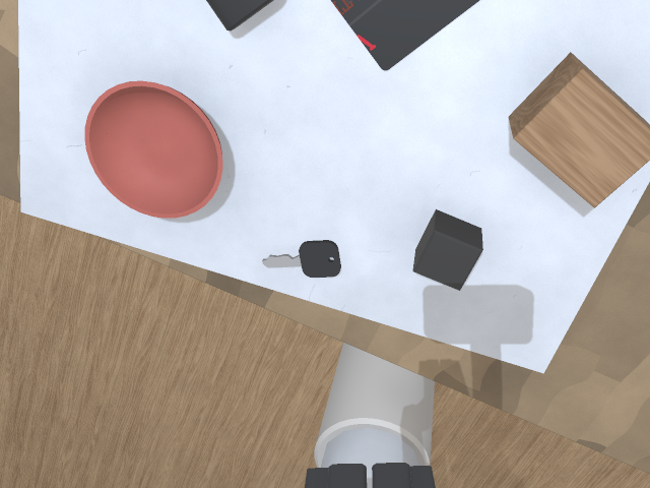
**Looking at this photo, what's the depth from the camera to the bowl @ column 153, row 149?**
Roughly 40.2 cm.

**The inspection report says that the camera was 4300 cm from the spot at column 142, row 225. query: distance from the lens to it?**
4300 cm can't be right. It looks like about 43.6 cm.

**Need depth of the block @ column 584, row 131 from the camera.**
Roughly 30.9 cm.

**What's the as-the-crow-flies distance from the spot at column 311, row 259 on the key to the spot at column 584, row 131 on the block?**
Roughly 19.1 cm.

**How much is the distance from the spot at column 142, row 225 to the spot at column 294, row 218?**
Roughly 10.9 cm.

